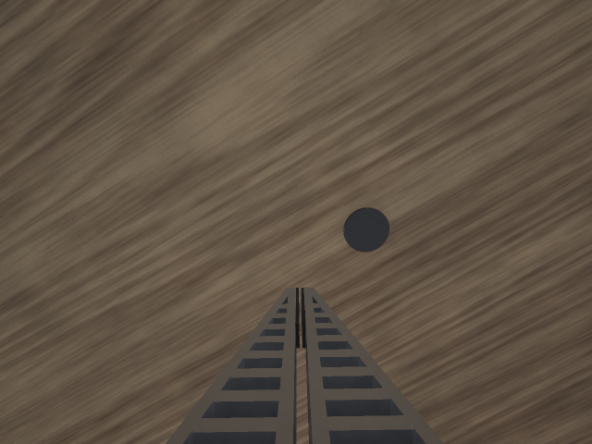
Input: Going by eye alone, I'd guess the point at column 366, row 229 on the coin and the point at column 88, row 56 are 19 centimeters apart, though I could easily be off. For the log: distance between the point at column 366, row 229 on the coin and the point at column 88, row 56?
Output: I'd say 14.7 centimeters.
